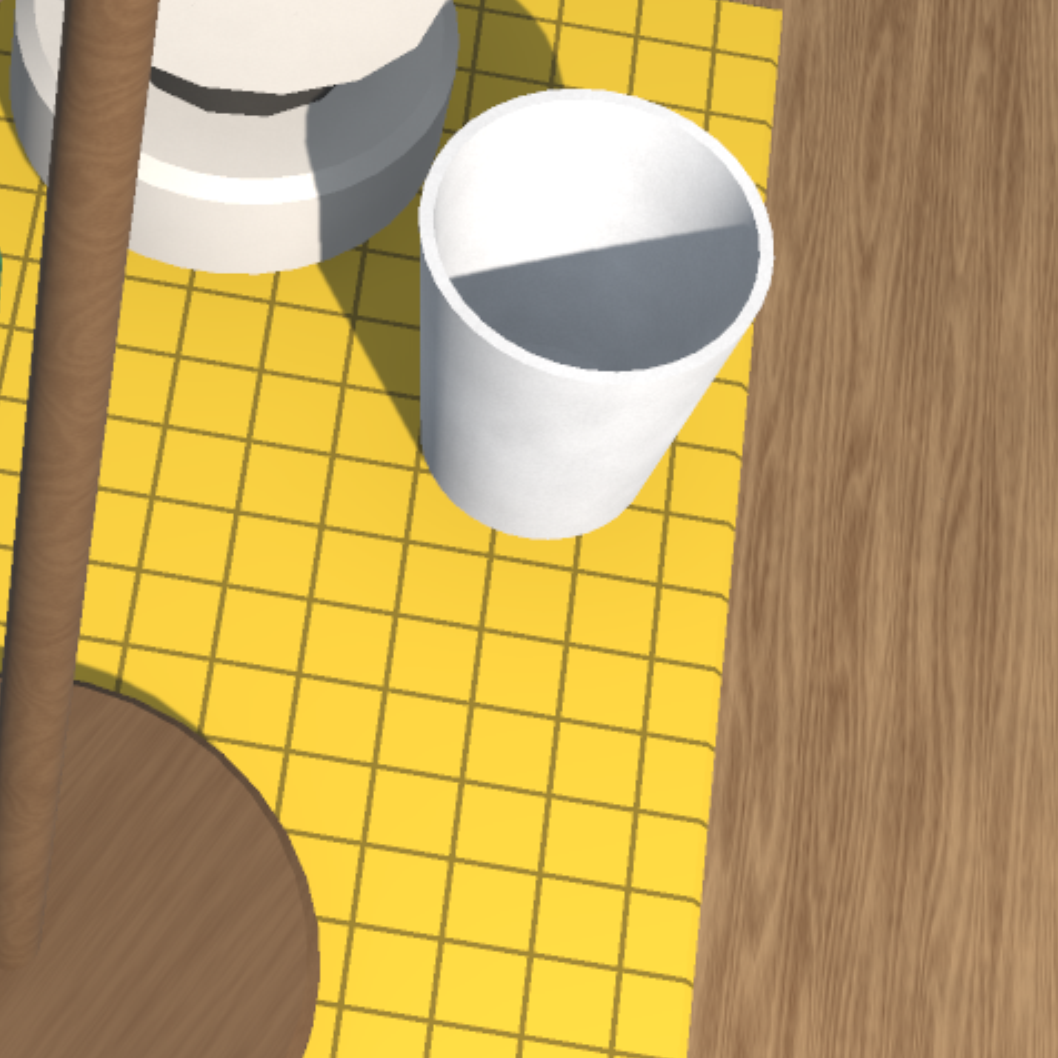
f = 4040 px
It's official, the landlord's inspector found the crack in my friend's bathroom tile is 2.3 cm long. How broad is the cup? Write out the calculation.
Depth: about 83.1 cm
Edge pixels: (421, 314), (754, 314)
Size in pixels = 754 - 421 = 333 px
Real size = depth * size in pixels / focal length = 83.1 * 333 / 4040 = 6.8 cm
